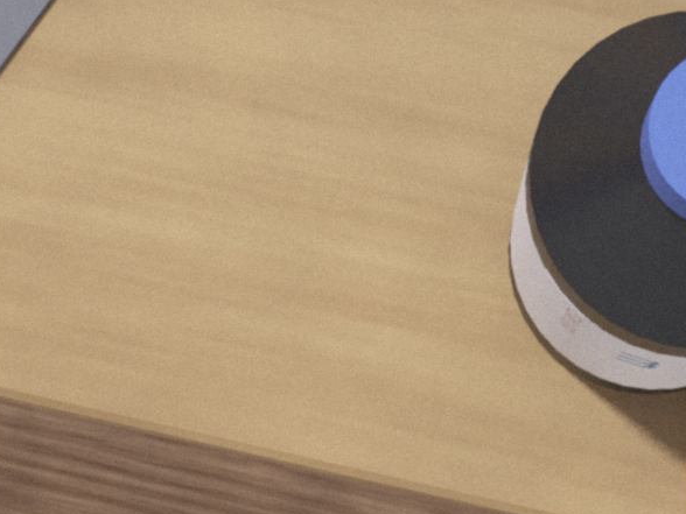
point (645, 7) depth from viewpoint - 0.488 m
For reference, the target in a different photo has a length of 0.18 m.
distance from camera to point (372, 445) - 0.474 m
